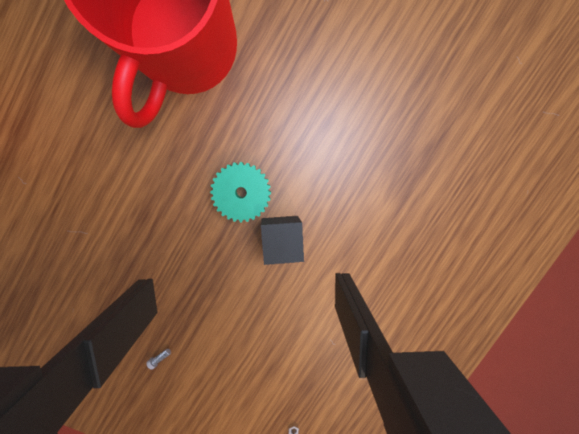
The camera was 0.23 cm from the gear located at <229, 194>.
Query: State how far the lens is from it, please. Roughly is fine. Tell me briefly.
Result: 0.23 cm can't be right. It looks like about 0.23 m.
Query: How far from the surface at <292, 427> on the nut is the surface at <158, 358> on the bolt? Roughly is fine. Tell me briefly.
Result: I get 0.15 m.
